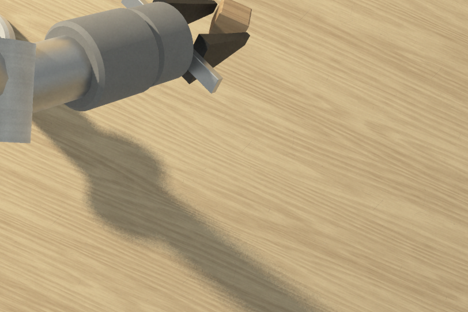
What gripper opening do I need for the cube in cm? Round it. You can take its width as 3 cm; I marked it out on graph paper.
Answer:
3 cm
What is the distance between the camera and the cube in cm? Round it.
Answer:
81 cm
